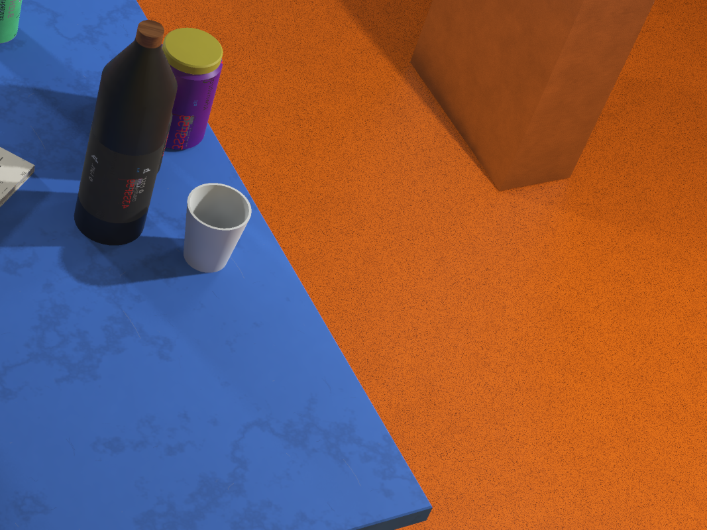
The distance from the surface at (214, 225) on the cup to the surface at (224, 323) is 0.14 m.
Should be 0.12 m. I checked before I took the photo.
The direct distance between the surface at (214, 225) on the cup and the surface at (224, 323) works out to 0.12 m.
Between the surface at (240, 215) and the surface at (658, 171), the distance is 1.49 m.
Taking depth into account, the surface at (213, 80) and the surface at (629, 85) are 1.58 m apart.
